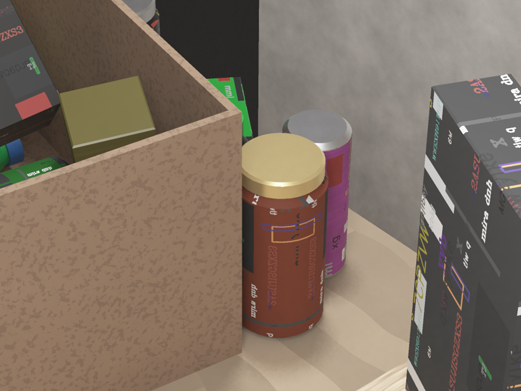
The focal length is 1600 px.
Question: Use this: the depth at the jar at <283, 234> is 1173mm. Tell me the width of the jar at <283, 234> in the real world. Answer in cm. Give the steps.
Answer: Distance from the camera ≈ 117.3 cm (as stated)
Edge pixels: (242, 235), (325, 235)
Apparent size = 325 - 242 = 83 px
Real size = distance from the camera × apparent size / focal length = 117.3 × 83 / 1600 = 6.1 cm
